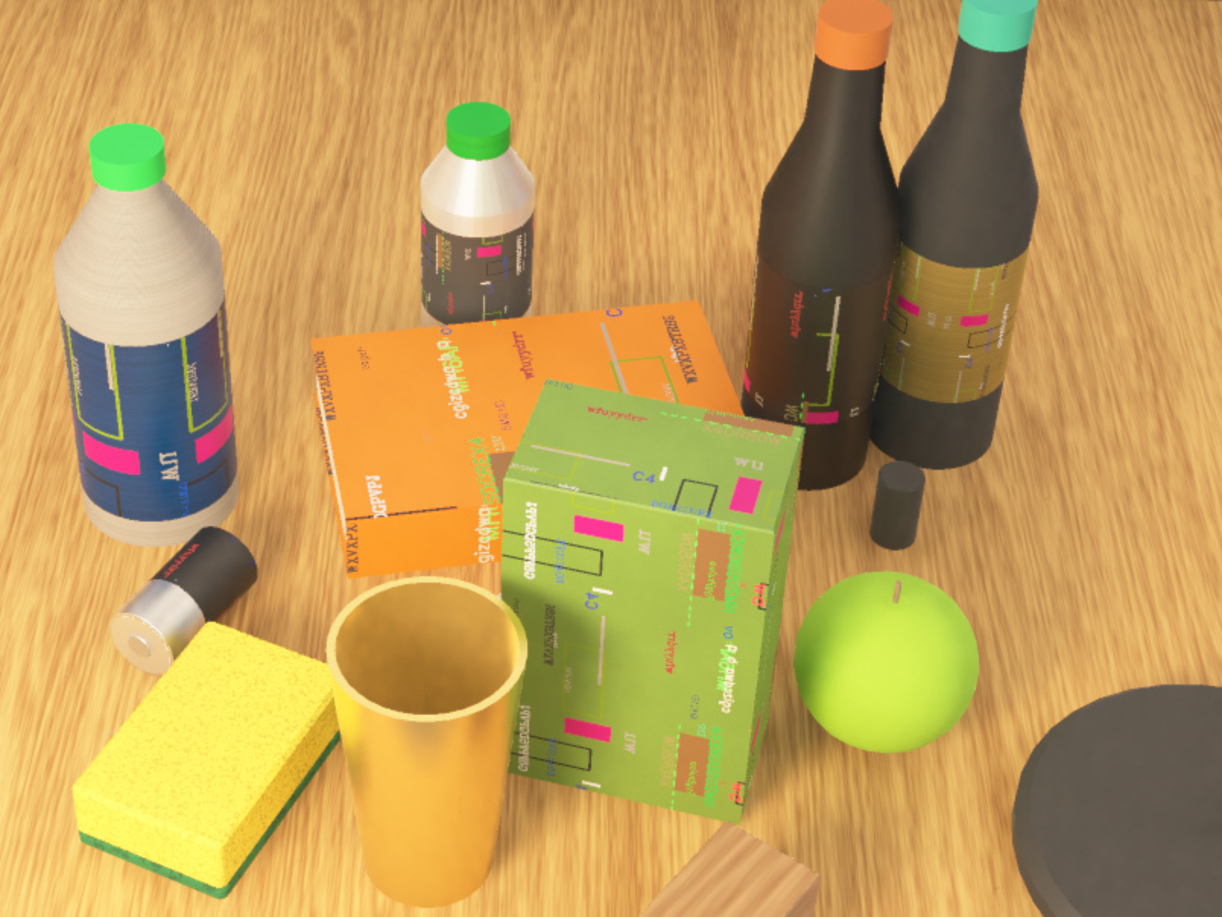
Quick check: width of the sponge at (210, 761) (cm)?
7cm.

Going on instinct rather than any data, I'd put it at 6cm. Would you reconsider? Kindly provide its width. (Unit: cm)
7cm.

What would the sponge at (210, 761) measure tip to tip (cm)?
10cm.

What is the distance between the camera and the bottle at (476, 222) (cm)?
111cm.

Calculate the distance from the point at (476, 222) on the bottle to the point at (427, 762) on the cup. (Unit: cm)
34cm.

